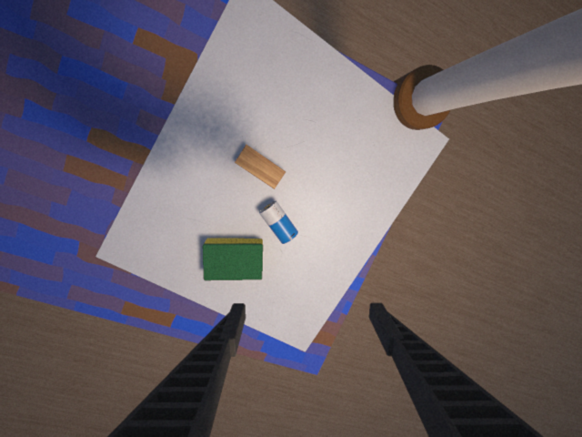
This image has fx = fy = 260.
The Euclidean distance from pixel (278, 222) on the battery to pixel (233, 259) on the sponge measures 8.9 cm.
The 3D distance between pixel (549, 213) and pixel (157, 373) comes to 206.2 cm.
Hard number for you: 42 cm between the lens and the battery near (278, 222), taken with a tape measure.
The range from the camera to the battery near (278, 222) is 42 cm.
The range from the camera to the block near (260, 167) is 41.1 cm.
